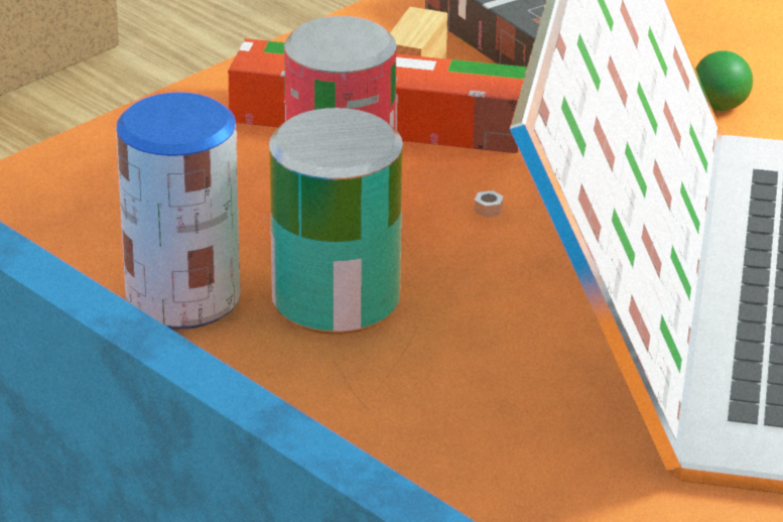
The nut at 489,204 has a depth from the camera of 4.7 feet.
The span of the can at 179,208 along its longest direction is 0.4 feet.
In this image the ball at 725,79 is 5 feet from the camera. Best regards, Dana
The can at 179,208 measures 0.2 feet across.
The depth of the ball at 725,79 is 5 feet.
